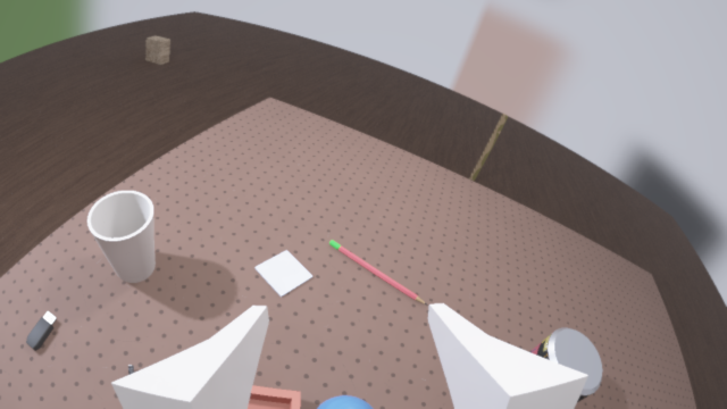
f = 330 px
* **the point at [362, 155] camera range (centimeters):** 62.2
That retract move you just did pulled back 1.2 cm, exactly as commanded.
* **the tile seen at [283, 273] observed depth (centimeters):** 35.9
